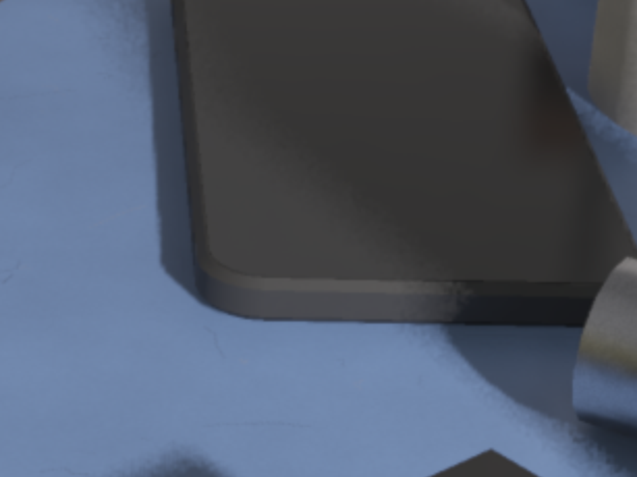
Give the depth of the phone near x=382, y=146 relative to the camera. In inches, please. about 17.8 inches
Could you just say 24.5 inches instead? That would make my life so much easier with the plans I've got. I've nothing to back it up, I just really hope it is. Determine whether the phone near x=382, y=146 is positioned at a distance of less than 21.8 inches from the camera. yes
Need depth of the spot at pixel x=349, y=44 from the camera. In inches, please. about 19.6 inches
